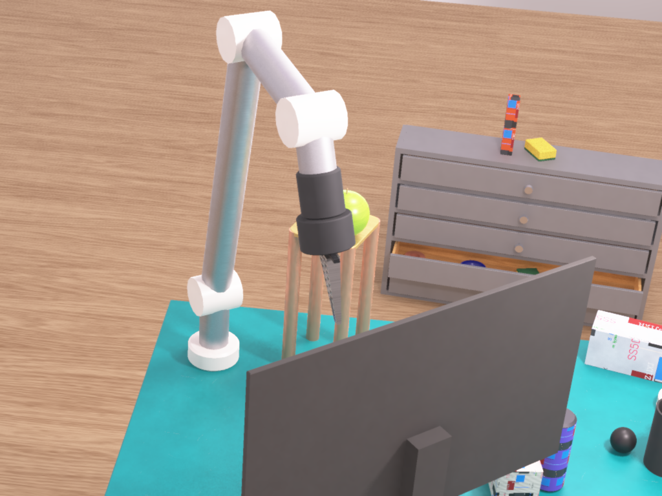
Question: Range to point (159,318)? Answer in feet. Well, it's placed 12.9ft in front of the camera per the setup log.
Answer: 12.9

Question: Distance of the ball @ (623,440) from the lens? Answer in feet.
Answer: 6.9

